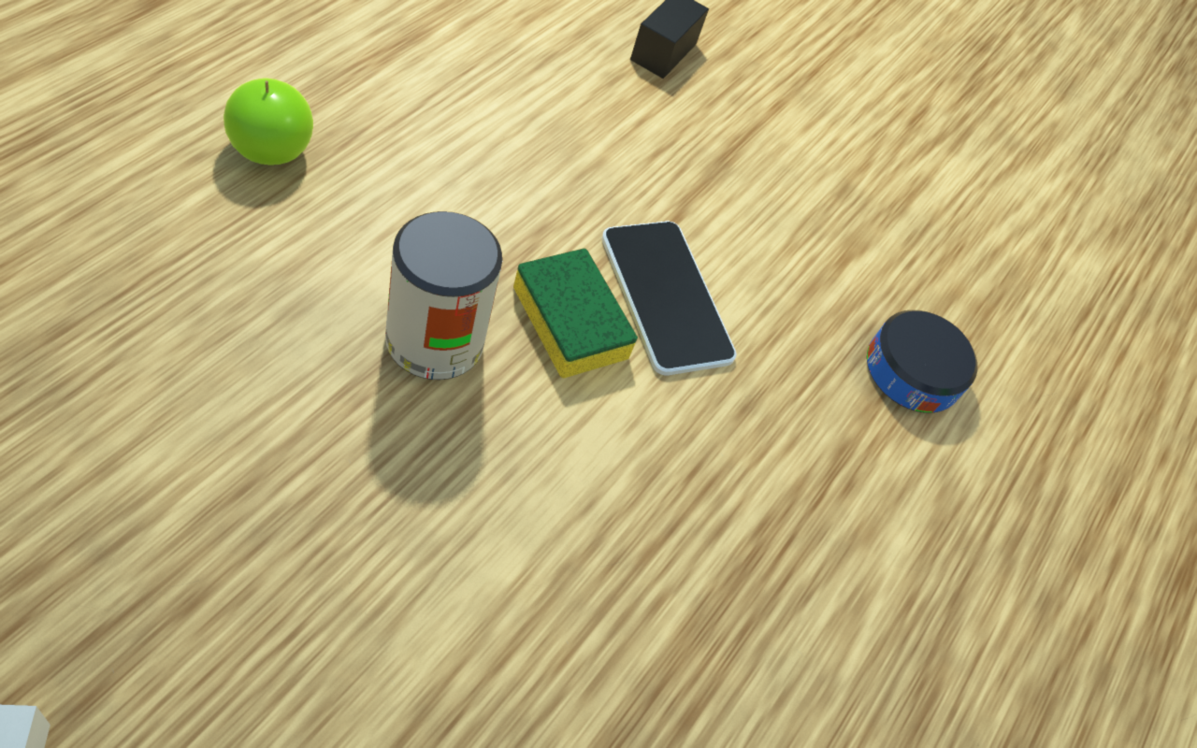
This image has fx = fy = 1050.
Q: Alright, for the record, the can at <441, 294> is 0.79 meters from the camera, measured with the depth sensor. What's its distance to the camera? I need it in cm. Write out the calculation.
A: Distance ≈ 79.0 cm (from the question)
There's nothing to calculate: the depth is 79.0 cm.
